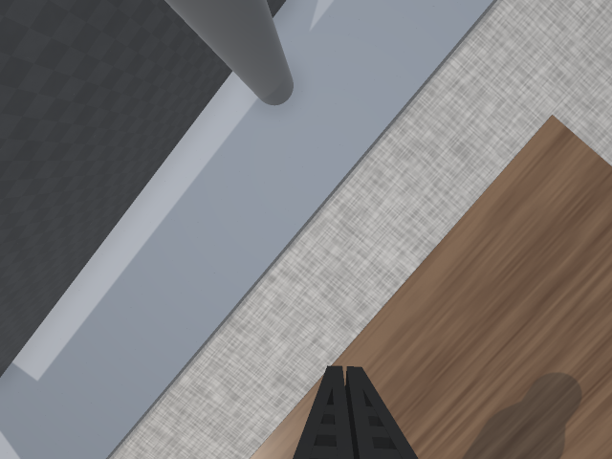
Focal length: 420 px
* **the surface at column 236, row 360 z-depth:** 259 millimetres
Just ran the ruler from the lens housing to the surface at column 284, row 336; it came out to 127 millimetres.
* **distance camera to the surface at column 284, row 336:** 127 millimetres
